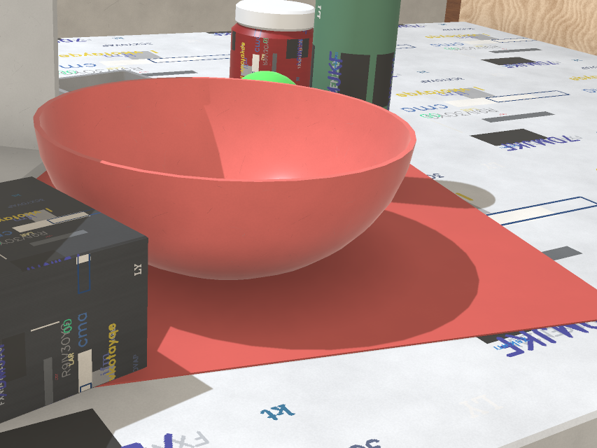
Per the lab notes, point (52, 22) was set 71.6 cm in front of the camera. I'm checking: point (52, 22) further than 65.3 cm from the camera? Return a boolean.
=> true
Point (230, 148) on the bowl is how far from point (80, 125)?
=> ~11.6 cm
